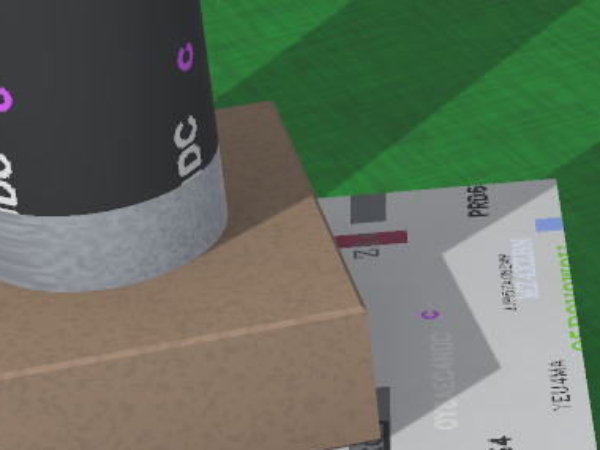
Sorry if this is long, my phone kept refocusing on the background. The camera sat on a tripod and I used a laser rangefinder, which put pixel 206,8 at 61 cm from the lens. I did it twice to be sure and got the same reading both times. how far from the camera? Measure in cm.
61 cm.
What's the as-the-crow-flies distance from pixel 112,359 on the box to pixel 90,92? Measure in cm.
3.8 cm.
